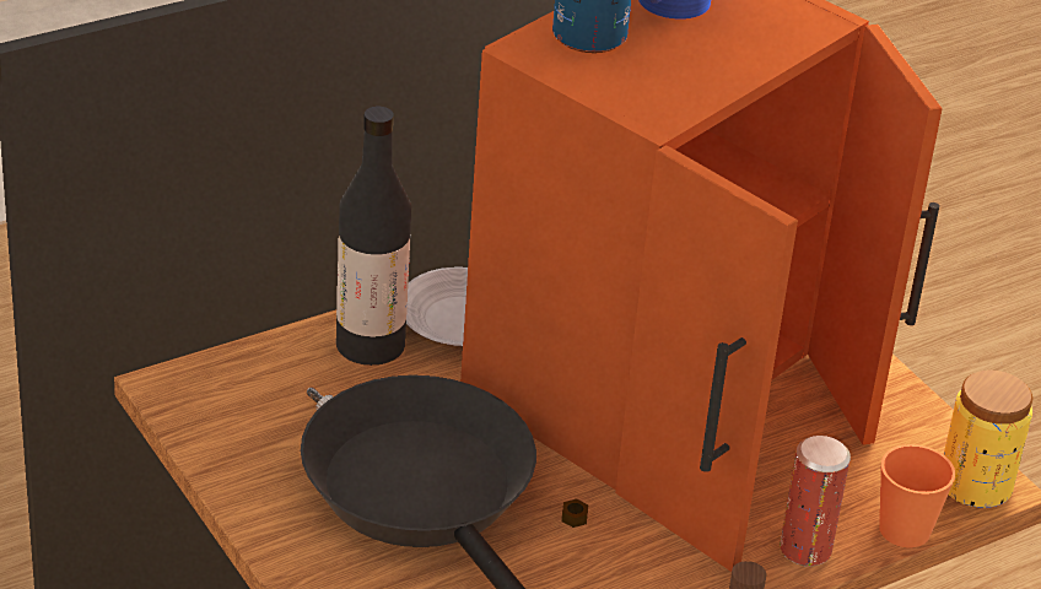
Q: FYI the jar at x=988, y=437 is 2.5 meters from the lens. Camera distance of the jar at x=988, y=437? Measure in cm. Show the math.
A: Depth = 250.0 cm (as stated)
No estimate is needed, so the answer is 250.0 cm.
